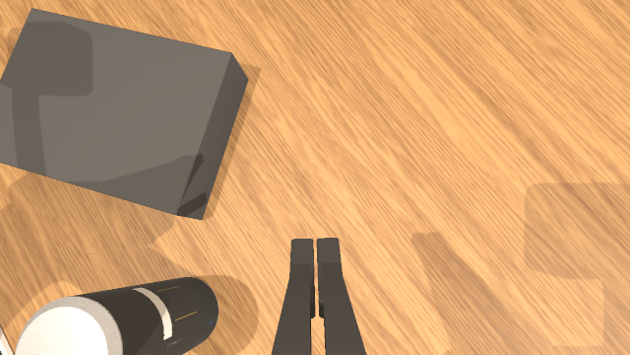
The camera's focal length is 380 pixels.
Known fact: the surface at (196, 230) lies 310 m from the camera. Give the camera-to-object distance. Roughly 313 mm. The 310 m figure must have the wrong number or unit.
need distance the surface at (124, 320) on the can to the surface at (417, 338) Around 201 mm
